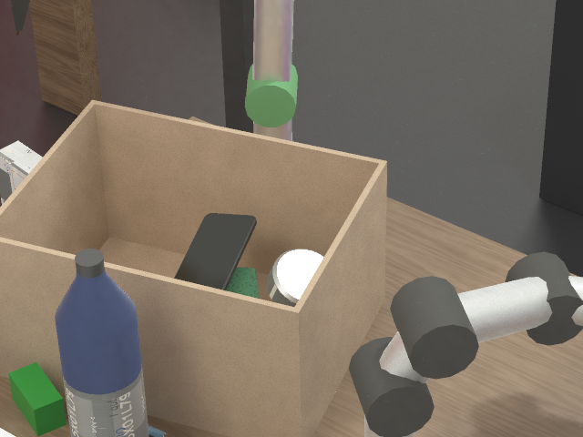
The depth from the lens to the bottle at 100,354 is 1.83 m.
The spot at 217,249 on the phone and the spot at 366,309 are 0.21 m apart.
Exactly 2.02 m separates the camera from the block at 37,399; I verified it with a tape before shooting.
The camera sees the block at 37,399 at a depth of 2.02 m.
